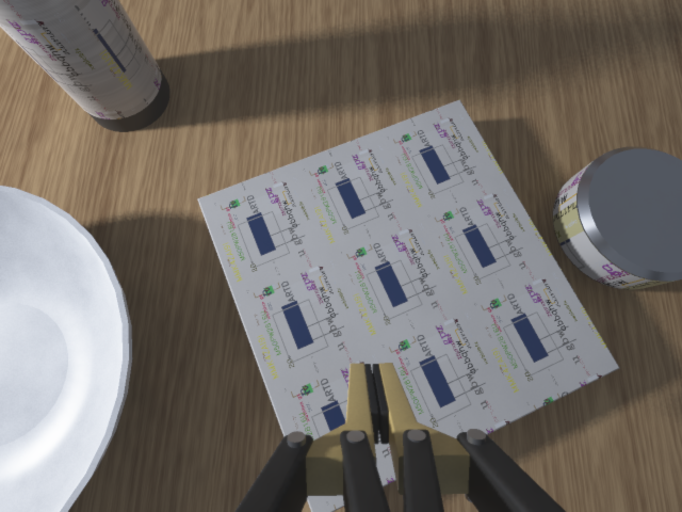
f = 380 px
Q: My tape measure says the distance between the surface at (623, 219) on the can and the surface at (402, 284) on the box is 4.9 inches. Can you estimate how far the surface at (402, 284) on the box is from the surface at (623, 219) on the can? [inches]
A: 4.9
